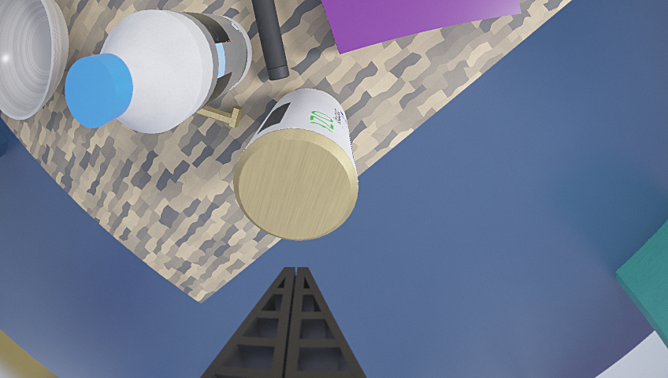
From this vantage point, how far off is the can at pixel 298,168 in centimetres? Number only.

15.4

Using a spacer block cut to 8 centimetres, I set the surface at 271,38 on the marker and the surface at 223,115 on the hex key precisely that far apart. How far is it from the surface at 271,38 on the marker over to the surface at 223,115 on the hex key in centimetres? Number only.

8

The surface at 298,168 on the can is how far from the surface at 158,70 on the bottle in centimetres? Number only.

8.5

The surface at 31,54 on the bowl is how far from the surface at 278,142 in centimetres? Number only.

34.3

